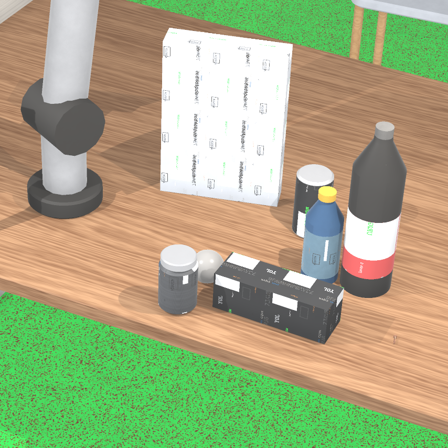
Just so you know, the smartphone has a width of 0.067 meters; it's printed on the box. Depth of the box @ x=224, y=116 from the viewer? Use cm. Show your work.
Physical size ~ 22.1 cm
Edge pixels: (161, 112), (285, 122)
Size in pixels = sqrt((285 - 161)**2 + (122 - 112)**2) = 124 px
Focal length ~ 1350 px
Depth = focal length * physical size / size in pixels = 1350 * 22.1 / 124 = 240.6 cm
